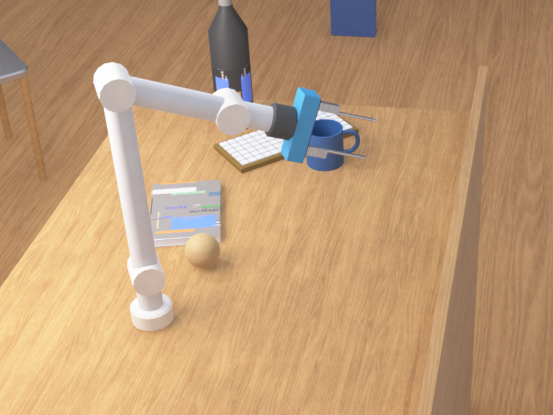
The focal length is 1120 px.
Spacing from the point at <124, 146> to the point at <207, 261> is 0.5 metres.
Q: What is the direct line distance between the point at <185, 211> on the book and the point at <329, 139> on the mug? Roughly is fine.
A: About 0.4 metres
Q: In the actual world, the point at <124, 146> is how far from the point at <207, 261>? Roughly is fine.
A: 0.5 metres
